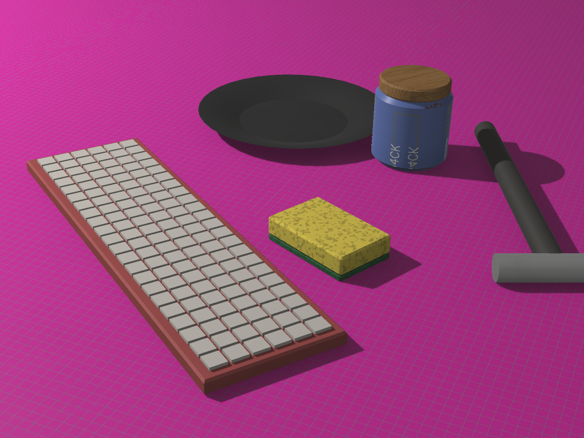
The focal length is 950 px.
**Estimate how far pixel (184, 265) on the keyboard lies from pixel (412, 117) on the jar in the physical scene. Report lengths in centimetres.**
about 32.4 centimetres

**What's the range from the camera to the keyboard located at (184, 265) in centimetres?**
about 84.8 centimetres

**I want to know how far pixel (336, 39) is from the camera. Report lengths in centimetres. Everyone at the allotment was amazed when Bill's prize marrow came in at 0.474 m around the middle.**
about 145.7 centimetres

